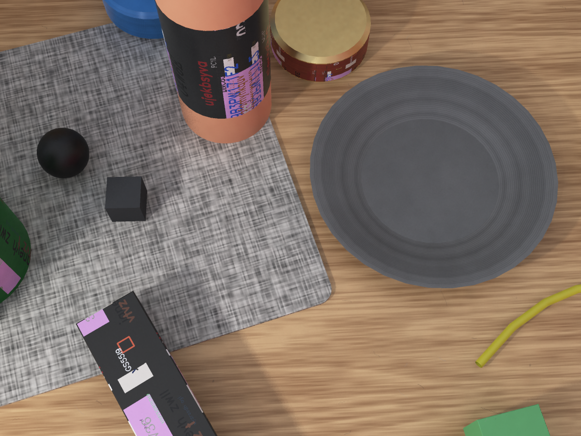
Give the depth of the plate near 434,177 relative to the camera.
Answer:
In camera coordinates, the plate near 434,177 has a depth of 60.6 cm.
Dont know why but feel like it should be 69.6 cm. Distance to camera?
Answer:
The camera is separated from the plate near 434,177 by 60.6 cm.
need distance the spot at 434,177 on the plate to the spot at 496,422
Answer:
Going straight from the spot at 434,177 on the plate to the spot at 496,422 covers 20.3 cm.
